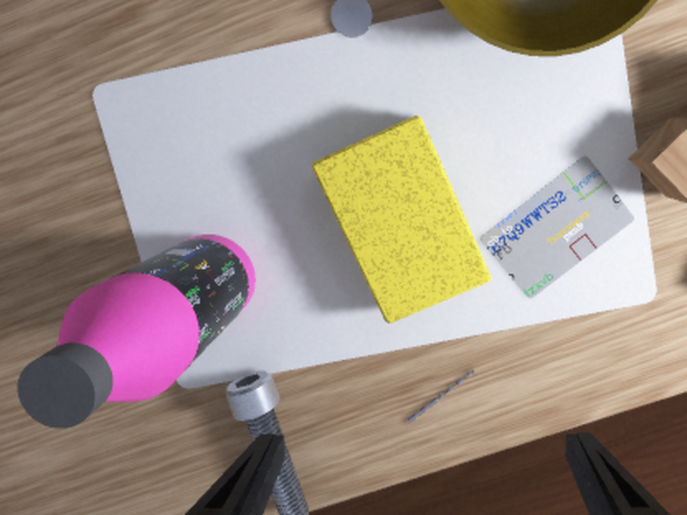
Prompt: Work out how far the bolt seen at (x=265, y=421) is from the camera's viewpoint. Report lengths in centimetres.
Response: 38.5 cm.

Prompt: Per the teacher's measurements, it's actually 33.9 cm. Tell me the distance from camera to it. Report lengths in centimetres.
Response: 33.9 cm.

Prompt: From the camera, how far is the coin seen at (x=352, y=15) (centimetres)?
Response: 29.5 cm.

